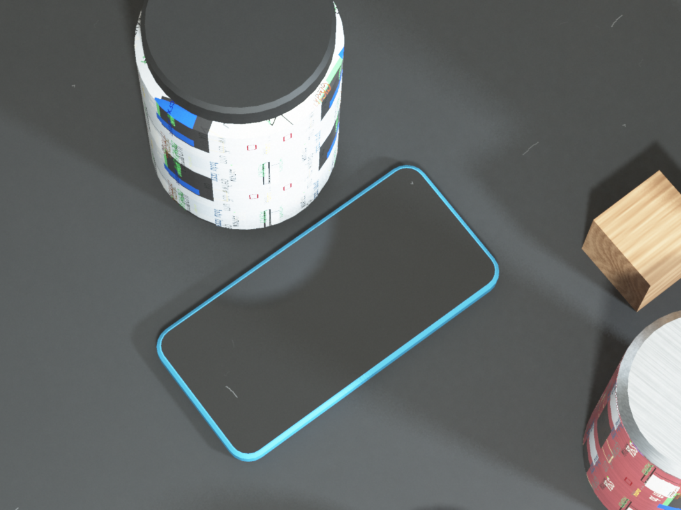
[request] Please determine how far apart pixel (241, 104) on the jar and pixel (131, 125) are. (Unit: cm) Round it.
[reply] 16
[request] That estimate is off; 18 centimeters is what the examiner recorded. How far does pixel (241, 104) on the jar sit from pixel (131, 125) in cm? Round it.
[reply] 18
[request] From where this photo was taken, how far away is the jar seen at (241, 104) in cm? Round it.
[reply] 99
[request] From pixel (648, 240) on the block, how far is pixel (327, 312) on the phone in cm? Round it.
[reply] 17
